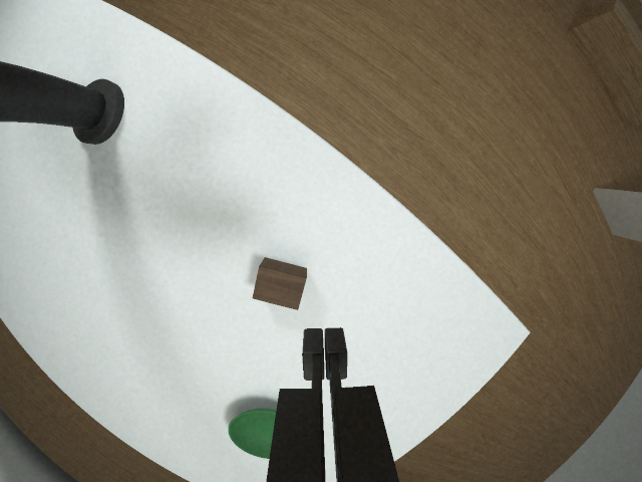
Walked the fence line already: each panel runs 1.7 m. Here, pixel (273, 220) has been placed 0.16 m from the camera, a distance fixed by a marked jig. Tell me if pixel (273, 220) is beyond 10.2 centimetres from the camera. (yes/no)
yes

